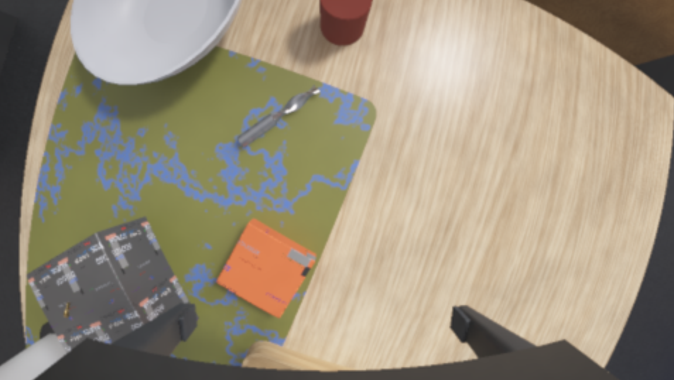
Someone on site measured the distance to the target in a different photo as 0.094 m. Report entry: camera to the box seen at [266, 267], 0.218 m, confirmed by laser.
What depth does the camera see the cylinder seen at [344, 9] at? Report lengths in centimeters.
About 17.5 centimeters.
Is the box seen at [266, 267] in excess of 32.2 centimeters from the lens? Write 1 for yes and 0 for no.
0
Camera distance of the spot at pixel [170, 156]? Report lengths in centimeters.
About 22.6 centimeters.
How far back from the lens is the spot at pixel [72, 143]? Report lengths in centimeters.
About 22.2 centimeters.
